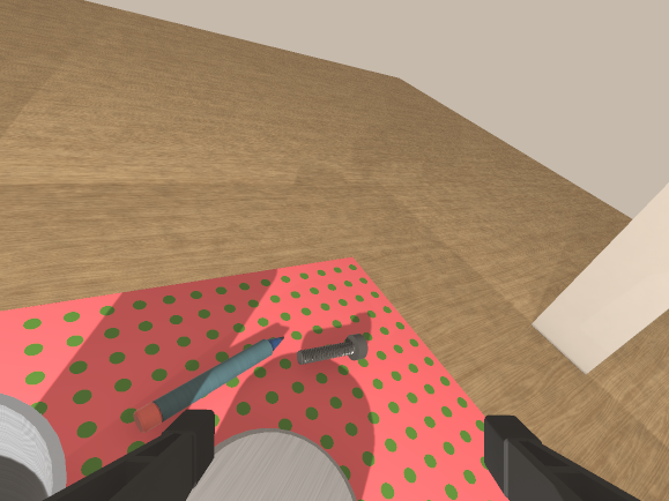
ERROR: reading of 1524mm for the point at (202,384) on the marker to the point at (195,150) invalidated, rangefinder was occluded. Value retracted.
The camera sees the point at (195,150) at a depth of 1834mm.
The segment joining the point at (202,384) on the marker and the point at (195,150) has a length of 1828mm.
